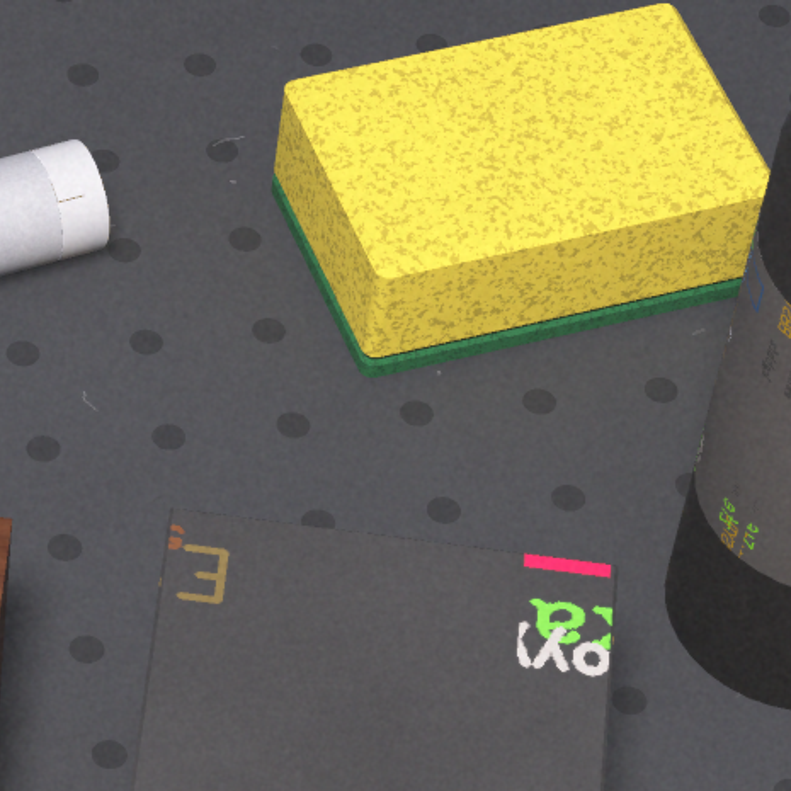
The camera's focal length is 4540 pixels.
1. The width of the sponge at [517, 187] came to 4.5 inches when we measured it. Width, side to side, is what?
4.5 inches
